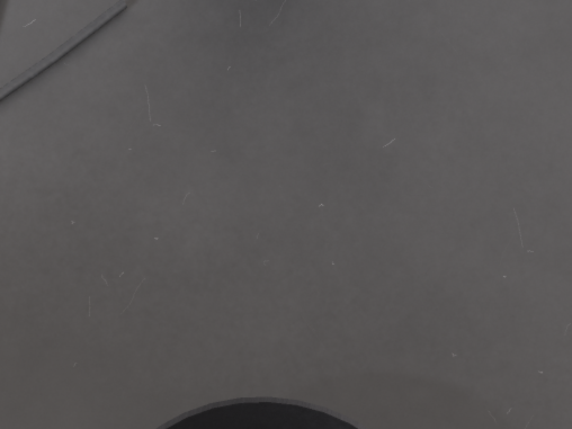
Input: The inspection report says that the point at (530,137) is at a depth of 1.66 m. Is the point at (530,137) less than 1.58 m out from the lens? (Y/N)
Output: N
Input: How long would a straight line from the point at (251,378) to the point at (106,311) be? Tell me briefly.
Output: 0.1 m
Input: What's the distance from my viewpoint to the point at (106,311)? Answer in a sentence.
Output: That's 1.56 m.
